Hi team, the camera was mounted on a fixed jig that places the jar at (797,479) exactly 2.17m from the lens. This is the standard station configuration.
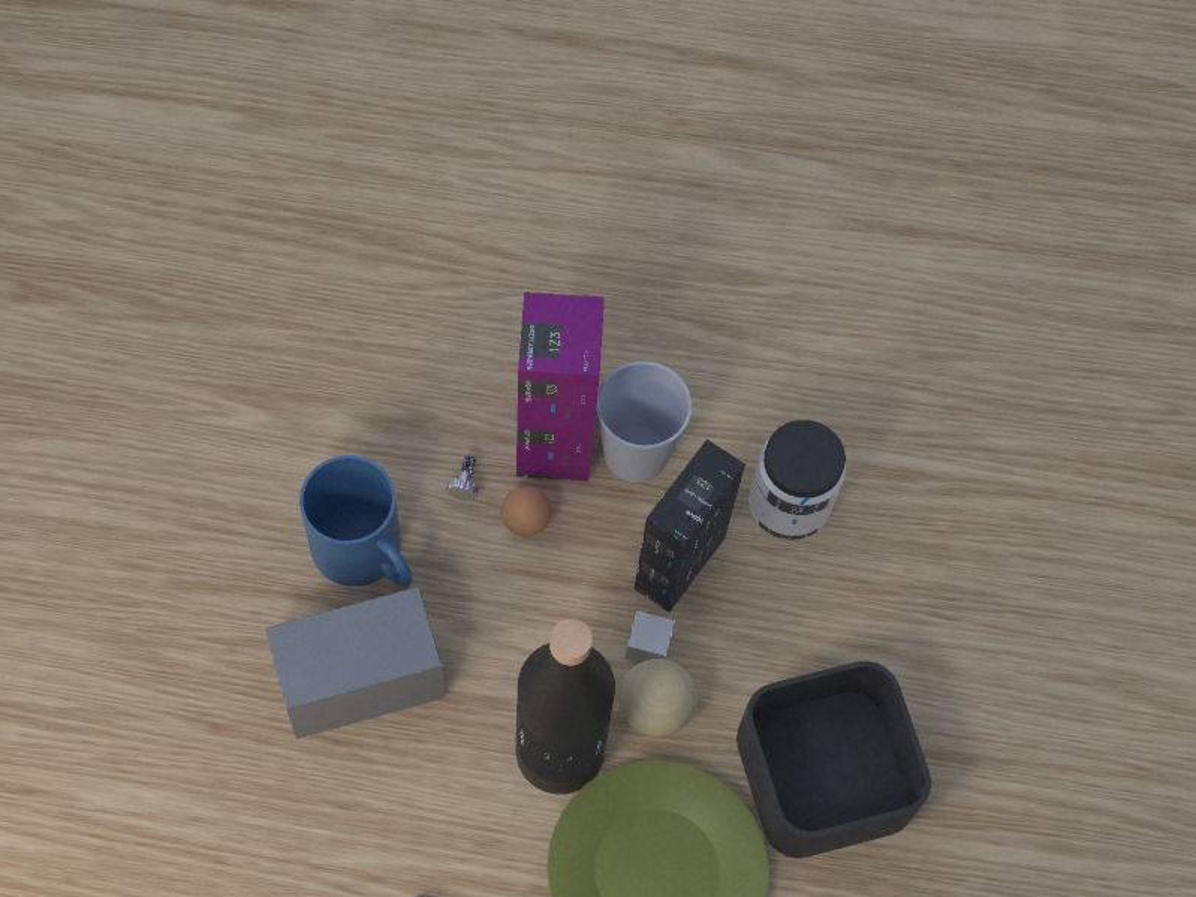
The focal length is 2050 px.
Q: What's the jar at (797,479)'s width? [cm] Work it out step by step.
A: Distance ≈ 217.0 cm, as given
Endpoints: (758, 466), (837, 493)
Apparent size = √((837 − 758)² + (493 − 466)²) = 83 px
Real size = distance × apparent size ÷ focal length = 217.0 × 83 ÷ 2050 = 8.8 cm
